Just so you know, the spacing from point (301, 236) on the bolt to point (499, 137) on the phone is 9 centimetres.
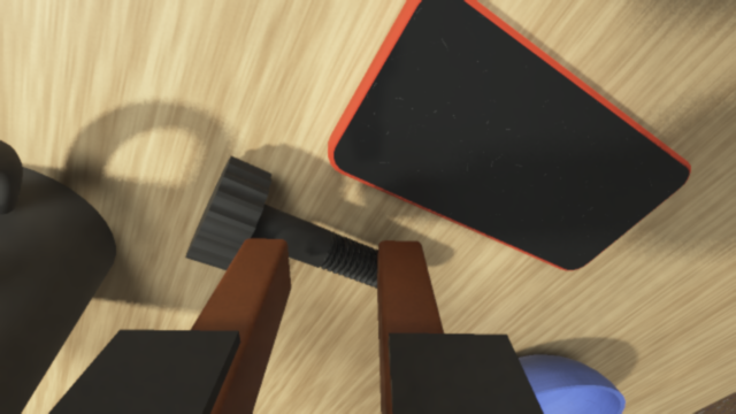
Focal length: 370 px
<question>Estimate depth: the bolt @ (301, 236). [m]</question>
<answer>0.147</answer>
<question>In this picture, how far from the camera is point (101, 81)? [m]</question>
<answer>0.129</answer>
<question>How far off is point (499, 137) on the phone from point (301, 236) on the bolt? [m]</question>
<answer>0.09</answer>
